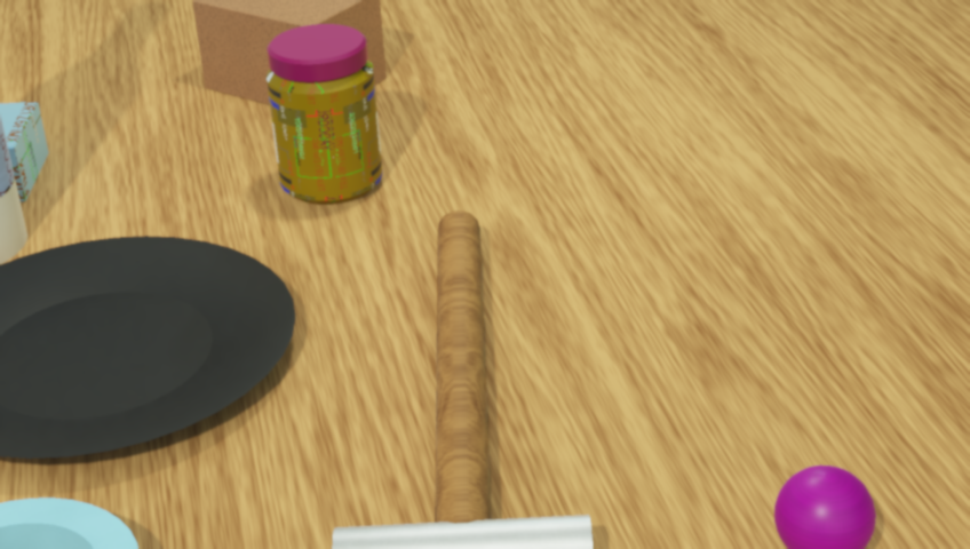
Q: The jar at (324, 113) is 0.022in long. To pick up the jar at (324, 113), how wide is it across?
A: 2.5in
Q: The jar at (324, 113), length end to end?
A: Roughly 4.4in. The 0.022in figure must have the wrong number or unit.
